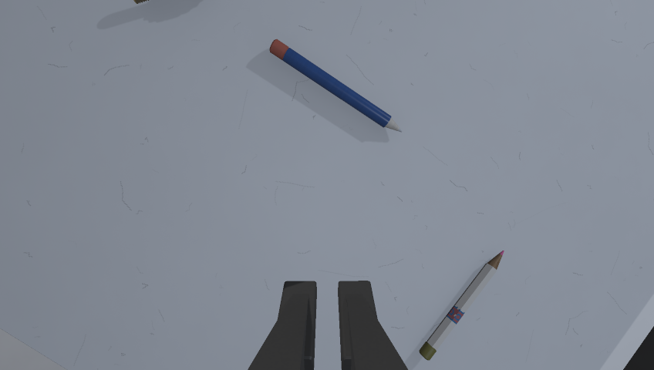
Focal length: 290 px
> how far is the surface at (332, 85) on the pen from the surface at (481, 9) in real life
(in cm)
14.4 cm
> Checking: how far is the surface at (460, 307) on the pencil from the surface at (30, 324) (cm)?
31.6 cm
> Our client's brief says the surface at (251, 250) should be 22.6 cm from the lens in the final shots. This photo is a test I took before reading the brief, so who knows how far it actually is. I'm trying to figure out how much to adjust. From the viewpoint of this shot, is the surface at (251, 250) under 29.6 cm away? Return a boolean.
true
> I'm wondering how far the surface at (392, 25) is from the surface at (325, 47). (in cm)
5.7 cm
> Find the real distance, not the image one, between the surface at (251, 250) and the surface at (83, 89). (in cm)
16.2 cm
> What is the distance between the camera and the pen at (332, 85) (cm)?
21.4 cm
